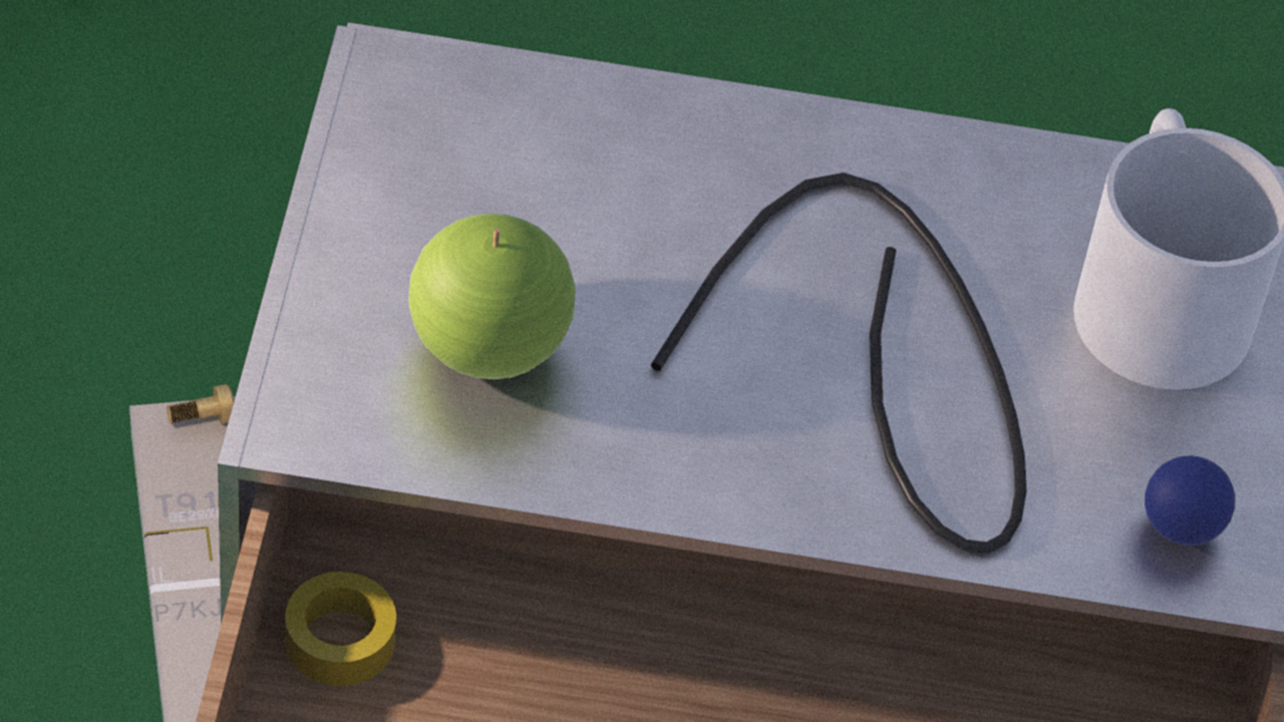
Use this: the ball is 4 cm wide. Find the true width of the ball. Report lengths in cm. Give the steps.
Actual span ≈ 4.0 cm (from the question)
So the width is 4.0 cm.
